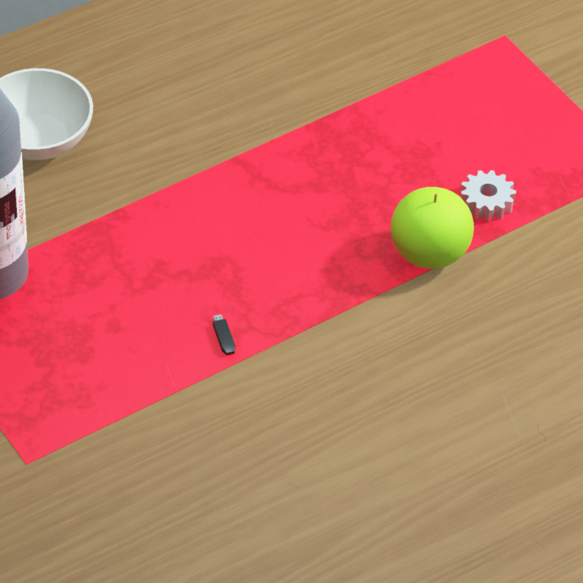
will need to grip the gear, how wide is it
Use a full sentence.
The span of the gear from edge to edge is 0.05 meters.
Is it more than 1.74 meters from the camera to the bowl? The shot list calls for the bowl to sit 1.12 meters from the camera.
yes
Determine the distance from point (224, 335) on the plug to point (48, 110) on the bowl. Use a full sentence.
The 3D distance between point (224, 335) on the plug and point (48, 110) on the bowl comes to 0.32 meters.
